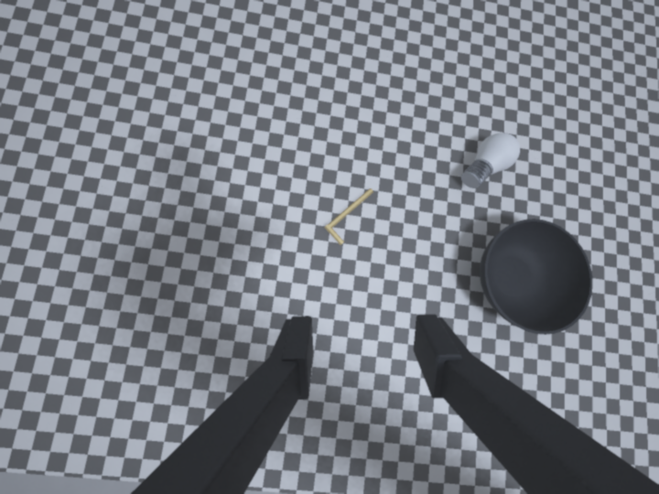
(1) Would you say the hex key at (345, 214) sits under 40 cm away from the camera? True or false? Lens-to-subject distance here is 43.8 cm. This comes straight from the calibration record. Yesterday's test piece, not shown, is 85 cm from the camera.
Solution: False
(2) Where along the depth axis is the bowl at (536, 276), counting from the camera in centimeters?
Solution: ~45.4 cm
